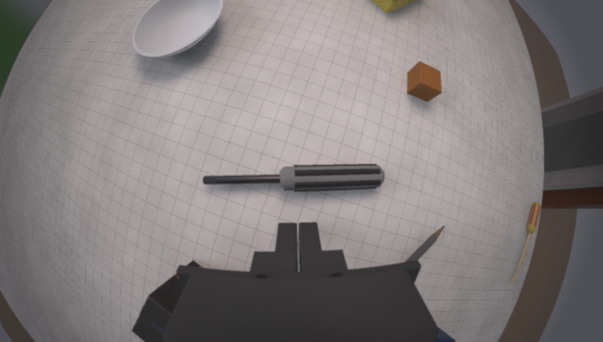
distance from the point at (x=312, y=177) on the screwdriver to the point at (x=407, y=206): 91 millimeters
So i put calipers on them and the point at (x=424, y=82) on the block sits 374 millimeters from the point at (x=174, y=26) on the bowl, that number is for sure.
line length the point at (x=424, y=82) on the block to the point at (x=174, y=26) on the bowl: 374 millimeters
